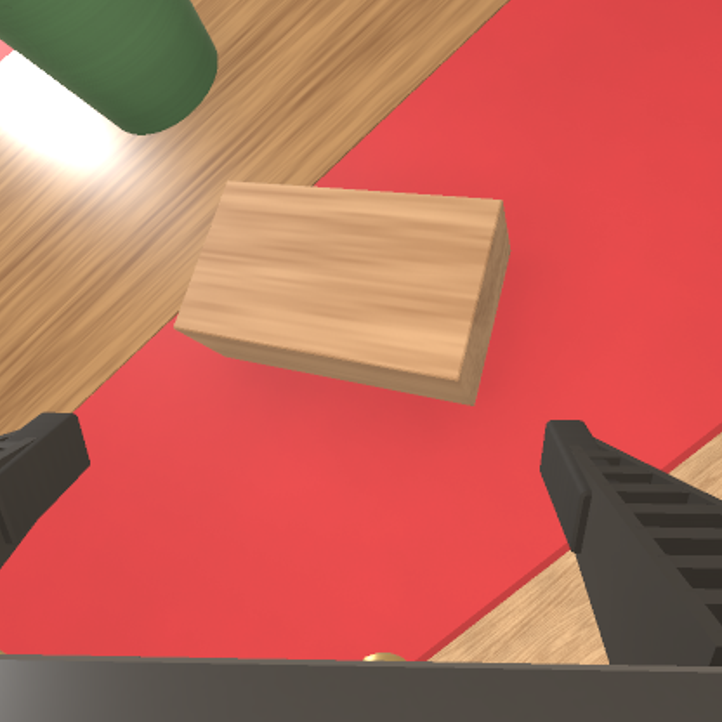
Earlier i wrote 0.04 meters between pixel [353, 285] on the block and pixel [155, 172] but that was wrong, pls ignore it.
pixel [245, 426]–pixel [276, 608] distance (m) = 0.06
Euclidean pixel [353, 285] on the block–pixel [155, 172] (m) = 0.134
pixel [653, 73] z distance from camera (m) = 0.175
